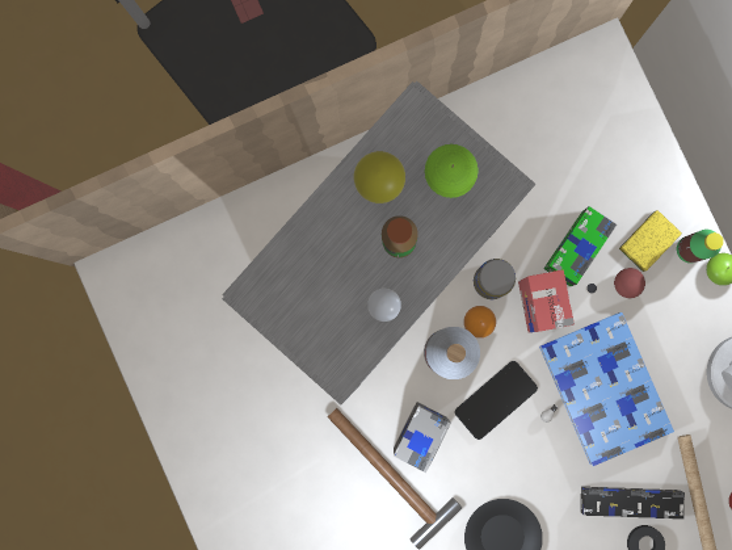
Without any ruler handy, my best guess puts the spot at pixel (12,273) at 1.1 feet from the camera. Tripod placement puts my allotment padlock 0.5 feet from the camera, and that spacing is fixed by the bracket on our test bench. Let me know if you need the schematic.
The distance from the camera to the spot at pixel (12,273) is 9.7 feet.
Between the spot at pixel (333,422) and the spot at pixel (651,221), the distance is 2.3 feet.
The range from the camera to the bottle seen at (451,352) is 5.5 feet.
